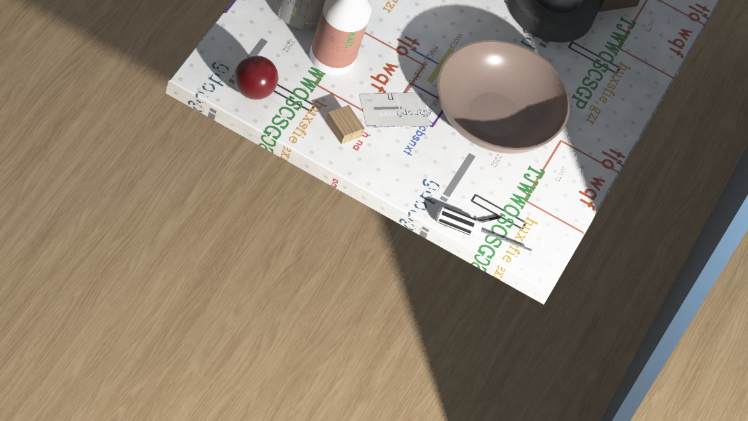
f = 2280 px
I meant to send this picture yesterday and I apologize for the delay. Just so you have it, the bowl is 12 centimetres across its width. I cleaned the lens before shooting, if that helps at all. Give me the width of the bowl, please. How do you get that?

Actual span ≈ 12.0 cm (as stated)
No estimate is needed, so the answer is 12.0 cm.
